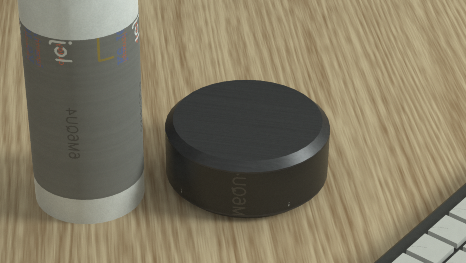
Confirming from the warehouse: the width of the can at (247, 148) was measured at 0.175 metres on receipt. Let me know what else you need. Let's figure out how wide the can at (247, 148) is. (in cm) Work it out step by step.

True size = 17.5 cm (your figure)
Answer: 17.5 cm
